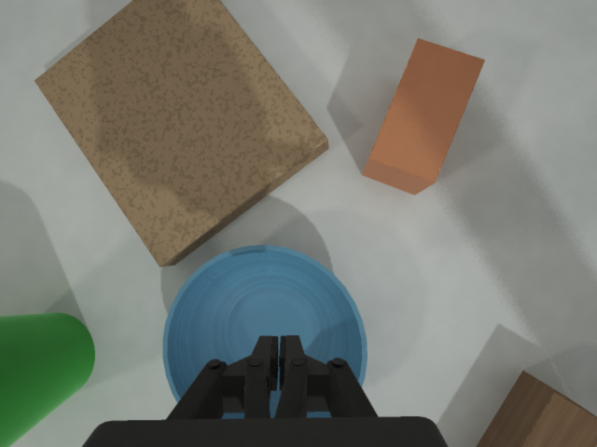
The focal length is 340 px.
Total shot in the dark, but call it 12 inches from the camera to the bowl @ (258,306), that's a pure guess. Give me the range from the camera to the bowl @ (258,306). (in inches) approx. 9 inches
